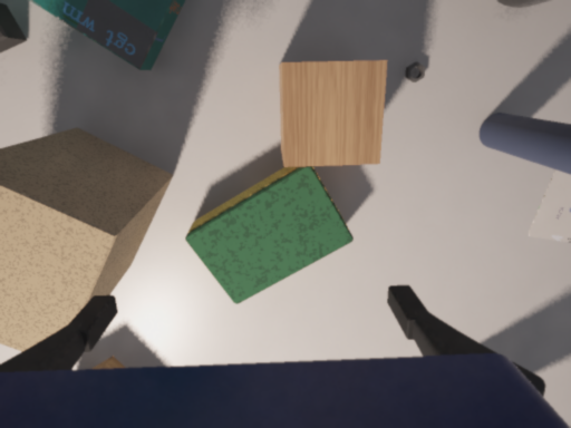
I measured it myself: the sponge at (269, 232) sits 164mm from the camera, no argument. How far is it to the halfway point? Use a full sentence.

It works out to 82mm.

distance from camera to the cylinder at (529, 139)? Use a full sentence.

The camera is separated from the cylinder at (529, 139) by 139mm.

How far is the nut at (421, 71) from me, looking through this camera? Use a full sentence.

The nut at (421, 71) is at a depth of 160mm.

